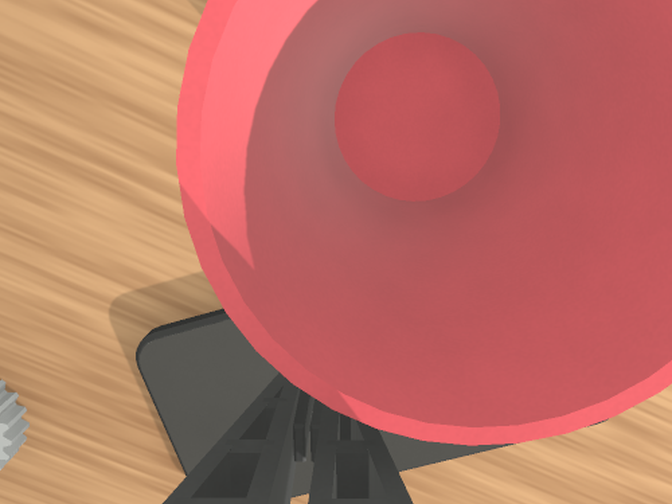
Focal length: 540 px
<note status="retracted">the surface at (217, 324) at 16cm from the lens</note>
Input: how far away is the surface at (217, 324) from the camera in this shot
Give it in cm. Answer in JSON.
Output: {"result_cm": 18}
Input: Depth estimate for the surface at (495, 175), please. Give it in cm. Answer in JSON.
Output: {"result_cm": 15}
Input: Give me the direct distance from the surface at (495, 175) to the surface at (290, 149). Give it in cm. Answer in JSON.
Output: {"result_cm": 7}
